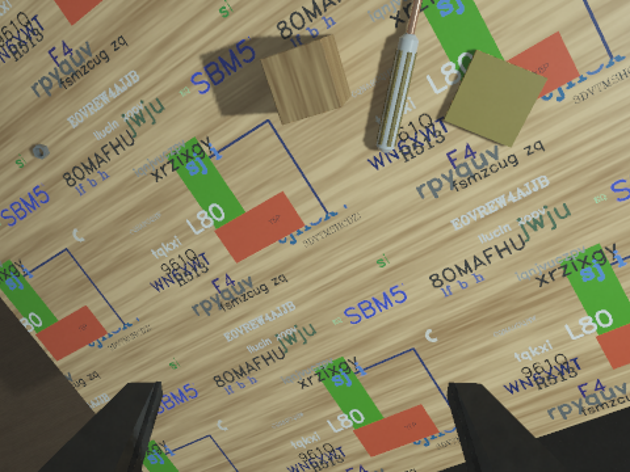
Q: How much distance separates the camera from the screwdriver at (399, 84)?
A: The depth is 363mm.
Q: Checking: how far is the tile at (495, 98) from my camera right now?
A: The tile at (495, 98) sits about 363mm away.
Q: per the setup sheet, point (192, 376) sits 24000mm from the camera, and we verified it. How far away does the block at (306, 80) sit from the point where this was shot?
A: It's 336mm away.
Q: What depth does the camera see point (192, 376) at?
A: 24000mm can't be right. It looks like about 492mm.
